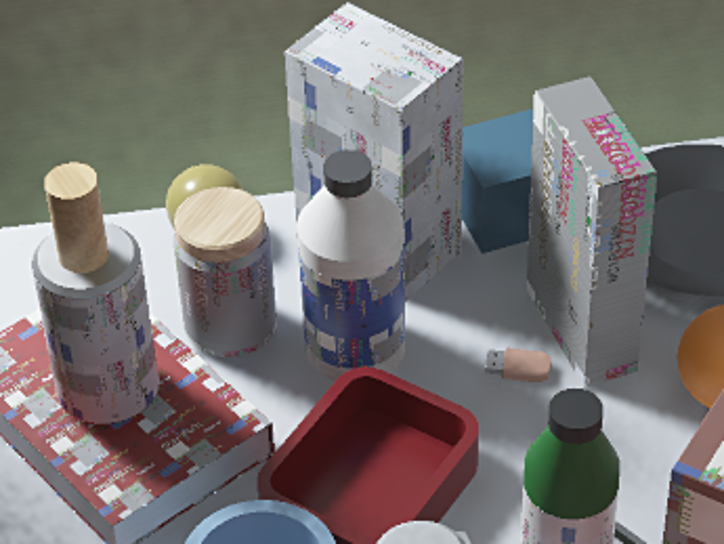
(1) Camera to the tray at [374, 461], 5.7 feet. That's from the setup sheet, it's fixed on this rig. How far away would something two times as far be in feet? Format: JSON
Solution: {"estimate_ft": 11.4}
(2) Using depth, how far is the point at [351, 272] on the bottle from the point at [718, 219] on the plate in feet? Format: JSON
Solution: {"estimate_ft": 1.3}
